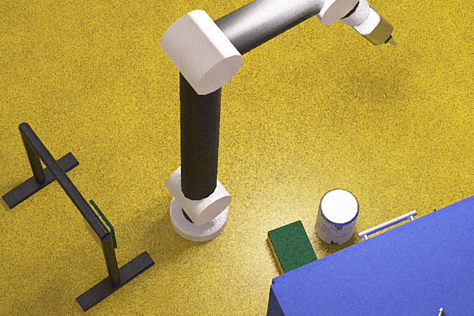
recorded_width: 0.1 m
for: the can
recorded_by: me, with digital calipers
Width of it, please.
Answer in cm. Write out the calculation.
True span ≈ 10.0 cm (as stated)
Answer: 10.0 cm
